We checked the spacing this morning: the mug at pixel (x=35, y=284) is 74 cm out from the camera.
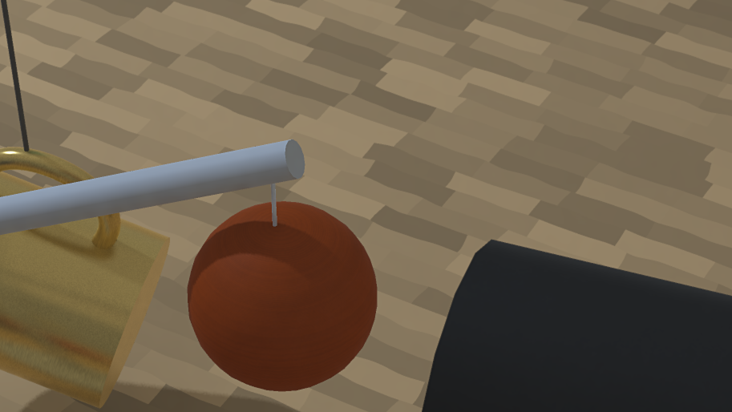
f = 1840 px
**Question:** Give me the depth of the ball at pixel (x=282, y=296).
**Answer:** Around 55.5 cm.

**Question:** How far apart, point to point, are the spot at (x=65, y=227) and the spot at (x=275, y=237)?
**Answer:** Around 21.3 cm.

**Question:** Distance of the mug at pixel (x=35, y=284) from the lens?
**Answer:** 74 cm.

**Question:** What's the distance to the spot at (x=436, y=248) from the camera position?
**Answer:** Around 91.5 cm.

